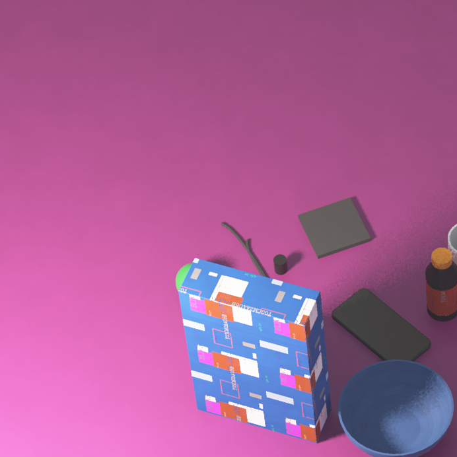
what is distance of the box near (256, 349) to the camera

12.4 ft.

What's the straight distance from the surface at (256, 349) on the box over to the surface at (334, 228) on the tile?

Straight line: 1.4 ft.

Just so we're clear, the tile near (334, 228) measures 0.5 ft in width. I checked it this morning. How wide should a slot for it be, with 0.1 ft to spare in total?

That would be 0.6 ft.

